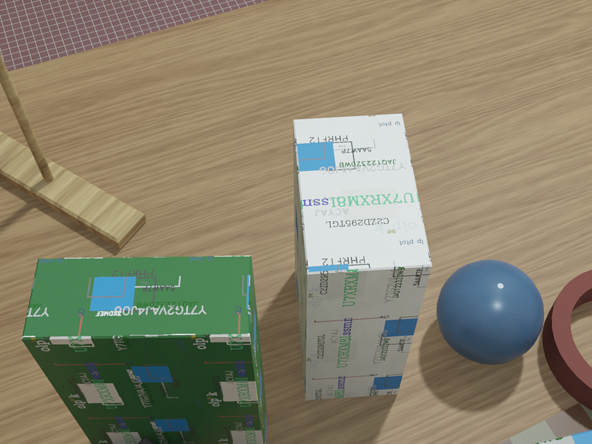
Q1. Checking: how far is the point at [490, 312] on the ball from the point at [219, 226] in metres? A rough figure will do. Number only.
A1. 0.21

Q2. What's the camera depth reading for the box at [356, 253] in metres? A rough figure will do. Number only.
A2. 0.37

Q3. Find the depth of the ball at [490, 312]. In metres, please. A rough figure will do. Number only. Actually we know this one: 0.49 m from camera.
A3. 0.49

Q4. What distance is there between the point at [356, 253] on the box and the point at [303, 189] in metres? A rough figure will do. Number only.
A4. 0.05

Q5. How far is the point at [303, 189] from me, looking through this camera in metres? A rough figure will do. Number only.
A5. 0.42

